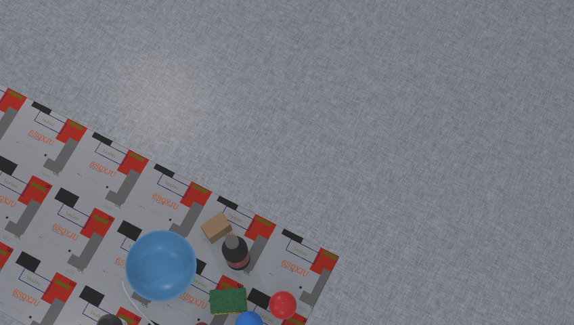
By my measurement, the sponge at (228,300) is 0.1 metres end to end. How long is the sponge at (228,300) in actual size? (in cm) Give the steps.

Real size: about 10.0 cm (given)
So the length is 10.0 cm.
